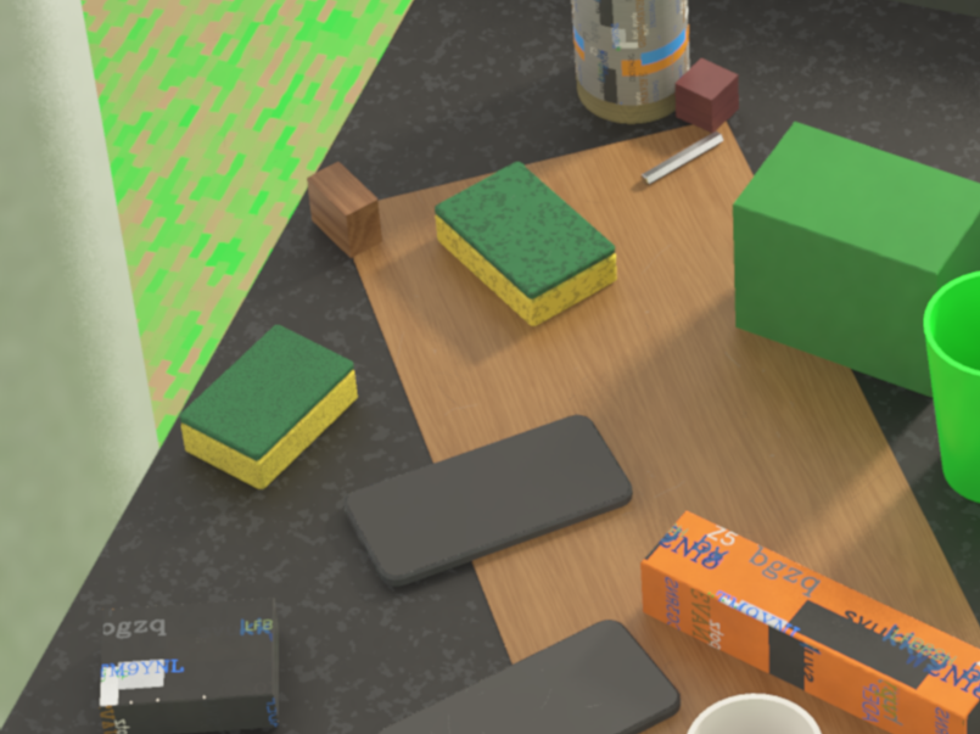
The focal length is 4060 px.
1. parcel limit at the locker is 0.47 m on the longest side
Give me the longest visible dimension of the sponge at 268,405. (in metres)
About 0.09 m.
